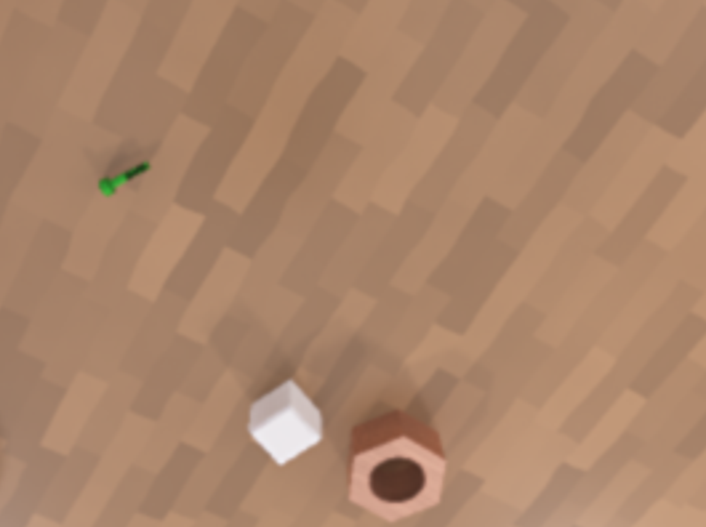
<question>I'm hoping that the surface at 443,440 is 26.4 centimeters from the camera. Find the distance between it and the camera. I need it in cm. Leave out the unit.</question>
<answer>29.8</answer>
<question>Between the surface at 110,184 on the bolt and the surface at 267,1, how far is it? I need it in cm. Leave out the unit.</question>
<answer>7.4</answer>
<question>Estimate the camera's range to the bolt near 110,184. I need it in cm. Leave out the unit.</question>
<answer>24.6</answer>
